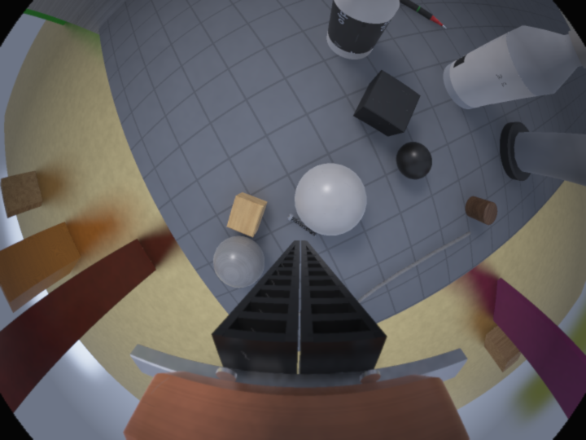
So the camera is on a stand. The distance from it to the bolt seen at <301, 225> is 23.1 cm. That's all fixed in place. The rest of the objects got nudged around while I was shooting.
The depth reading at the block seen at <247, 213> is 21.1 cm.
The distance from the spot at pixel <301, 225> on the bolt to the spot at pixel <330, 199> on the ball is 7.6 cm.
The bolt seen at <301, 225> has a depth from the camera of 23.1 cm.
